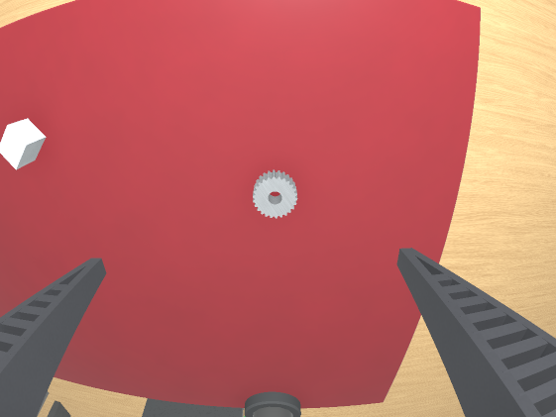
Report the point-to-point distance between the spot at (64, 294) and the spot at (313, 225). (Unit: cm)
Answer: 24.7
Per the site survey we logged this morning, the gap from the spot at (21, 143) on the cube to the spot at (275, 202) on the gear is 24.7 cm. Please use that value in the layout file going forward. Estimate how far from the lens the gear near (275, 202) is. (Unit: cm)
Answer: 27.1
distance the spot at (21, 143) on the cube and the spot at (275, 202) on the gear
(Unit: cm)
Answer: 24.7
